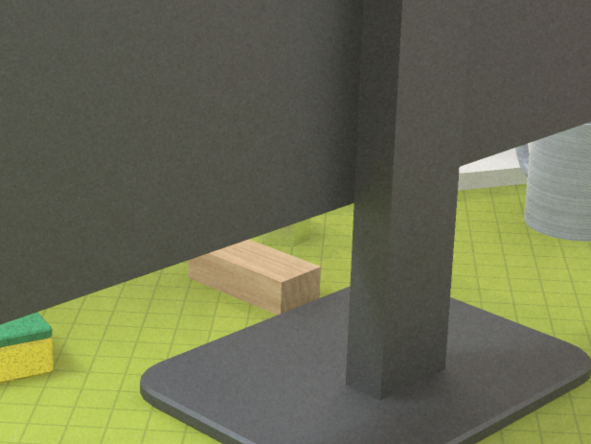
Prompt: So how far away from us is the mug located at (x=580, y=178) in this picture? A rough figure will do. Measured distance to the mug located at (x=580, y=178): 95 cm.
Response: 95 cm.

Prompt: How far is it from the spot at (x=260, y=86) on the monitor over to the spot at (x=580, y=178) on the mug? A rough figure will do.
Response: 36 cm.

